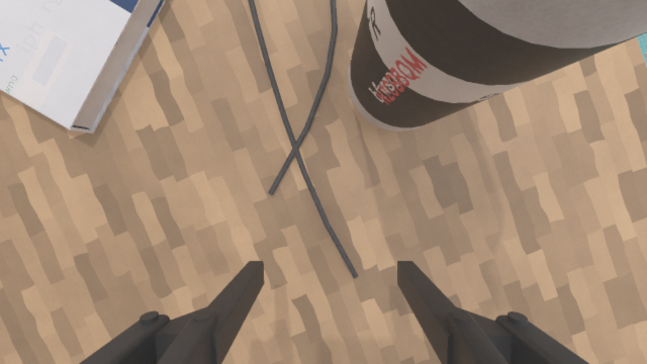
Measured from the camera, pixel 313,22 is 164mm away.
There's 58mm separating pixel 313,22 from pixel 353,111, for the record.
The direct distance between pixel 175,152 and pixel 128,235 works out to 60mm.
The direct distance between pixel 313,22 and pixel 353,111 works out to 58mm.
